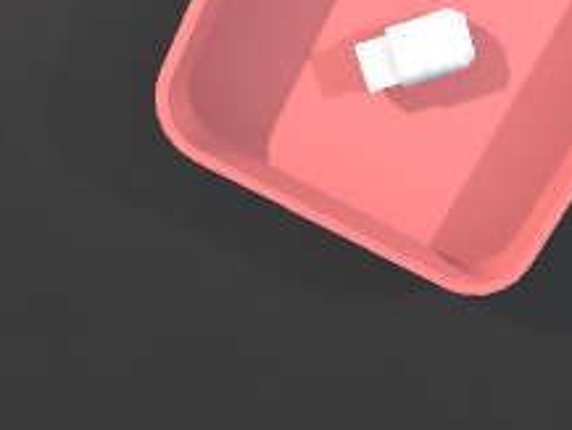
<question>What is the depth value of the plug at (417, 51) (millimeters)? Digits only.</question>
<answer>347</answer>
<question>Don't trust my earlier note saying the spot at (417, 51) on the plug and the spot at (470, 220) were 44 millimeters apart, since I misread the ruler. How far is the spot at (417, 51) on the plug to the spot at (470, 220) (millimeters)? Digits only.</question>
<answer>96</answer>
